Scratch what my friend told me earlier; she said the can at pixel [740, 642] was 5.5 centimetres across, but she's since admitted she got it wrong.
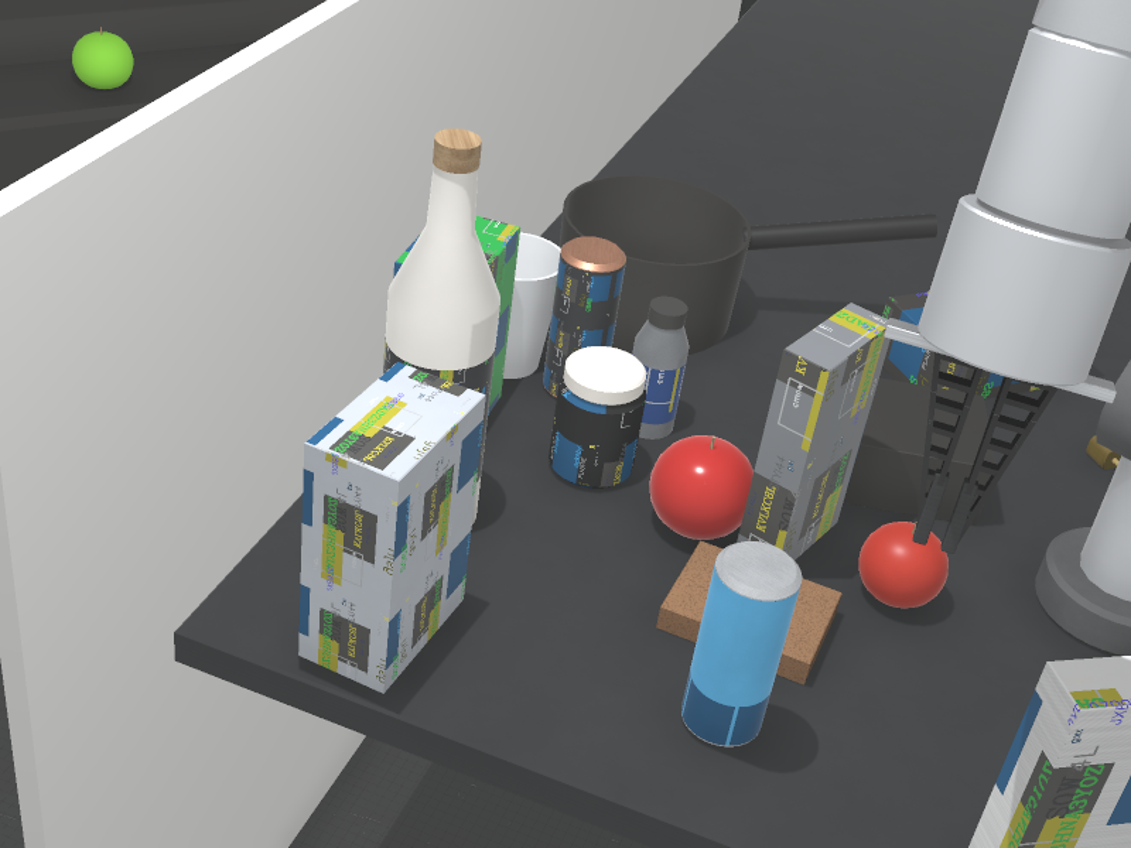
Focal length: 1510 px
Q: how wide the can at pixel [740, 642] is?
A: 5.1 centimetres
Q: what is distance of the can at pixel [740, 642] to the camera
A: 91.2 centimetres
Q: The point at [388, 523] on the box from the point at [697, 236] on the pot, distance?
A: 63.5 centimetres
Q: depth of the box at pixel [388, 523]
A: 89.1 centimetres
